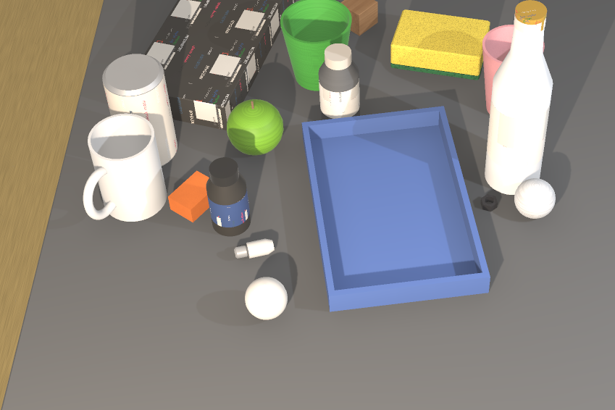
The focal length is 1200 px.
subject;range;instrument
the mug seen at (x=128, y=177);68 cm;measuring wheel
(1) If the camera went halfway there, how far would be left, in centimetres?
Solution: 34 cm.
